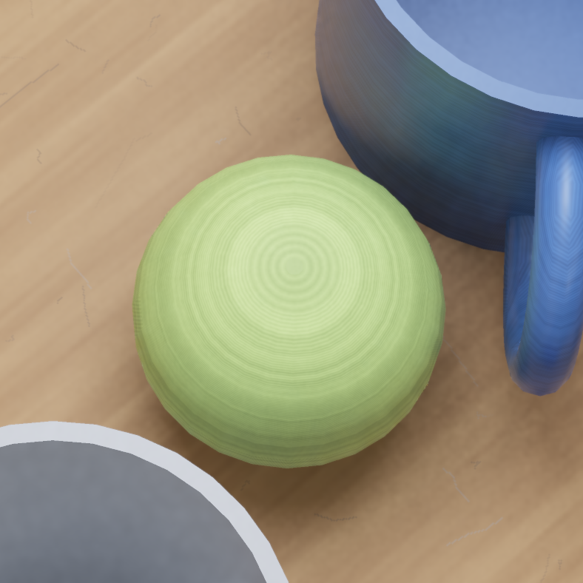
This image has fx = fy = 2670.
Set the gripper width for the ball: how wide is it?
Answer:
Around 0.053 m, I'd say.
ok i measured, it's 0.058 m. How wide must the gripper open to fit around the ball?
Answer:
0.058 m
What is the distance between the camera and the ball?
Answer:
That's 0.48 m.
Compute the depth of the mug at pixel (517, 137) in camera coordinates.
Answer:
0.48 m from the camera.
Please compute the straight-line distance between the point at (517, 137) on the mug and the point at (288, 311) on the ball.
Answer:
I get 0.052 m.
